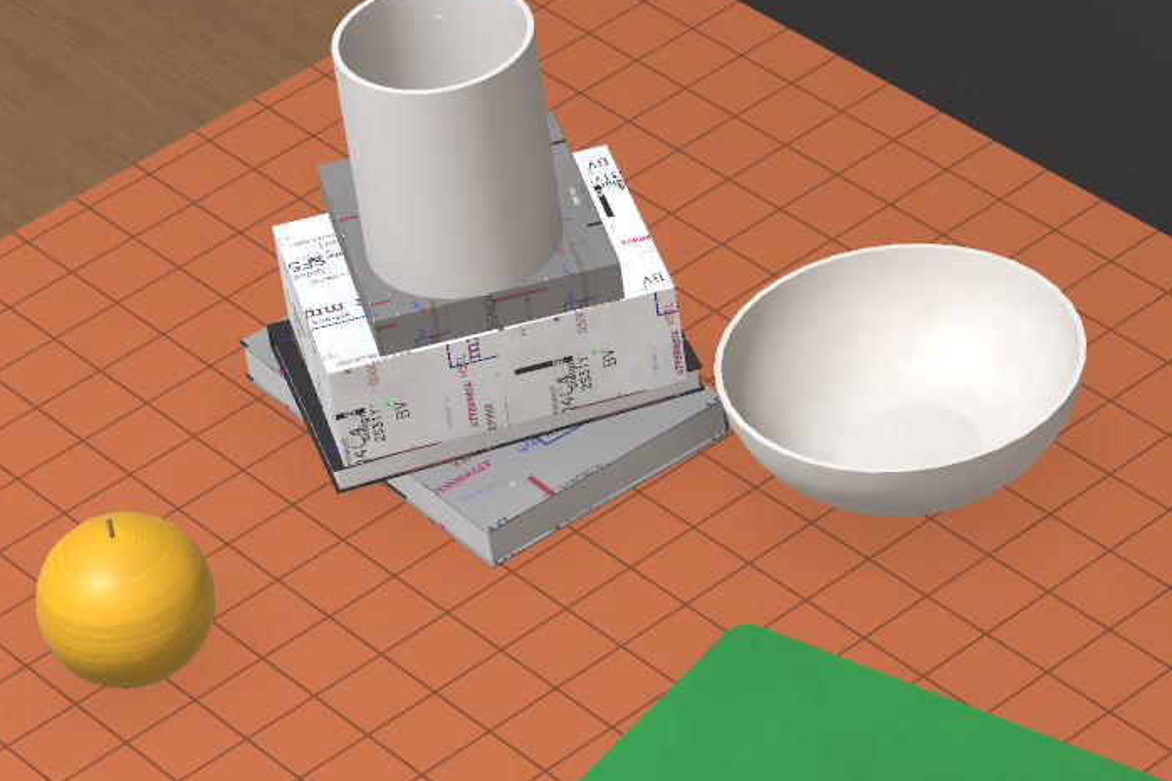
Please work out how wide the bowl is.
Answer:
I'd put it at 0.16 m.
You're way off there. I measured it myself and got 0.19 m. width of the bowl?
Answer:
It's 0.19 m.
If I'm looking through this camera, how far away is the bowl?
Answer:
The depth is 2.84 m.
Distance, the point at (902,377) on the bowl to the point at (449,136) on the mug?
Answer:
I get 0.31 m.
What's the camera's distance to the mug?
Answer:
The depth is 2.68 m.
